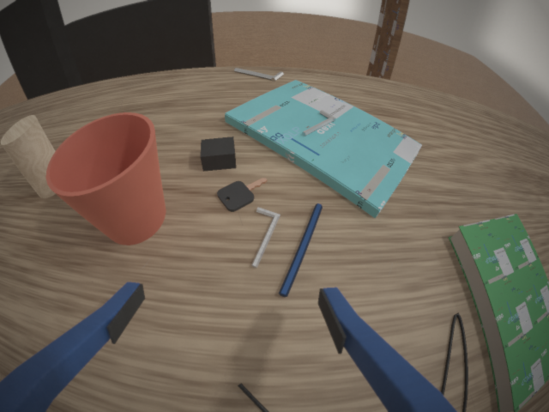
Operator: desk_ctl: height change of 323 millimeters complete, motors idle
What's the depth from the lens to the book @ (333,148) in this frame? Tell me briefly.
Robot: Approximately 247 millimeters.
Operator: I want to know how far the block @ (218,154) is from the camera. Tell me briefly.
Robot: That's 222 millimeters.
